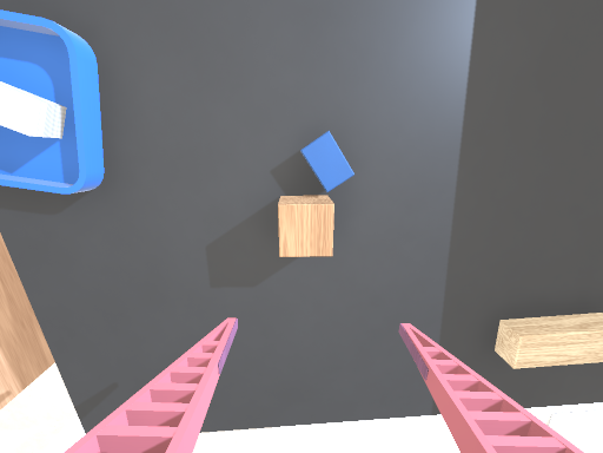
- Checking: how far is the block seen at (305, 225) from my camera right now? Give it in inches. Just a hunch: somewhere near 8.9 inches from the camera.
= 7.9
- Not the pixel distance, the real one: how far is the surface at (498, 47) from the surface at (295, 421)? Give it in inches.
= 17.8
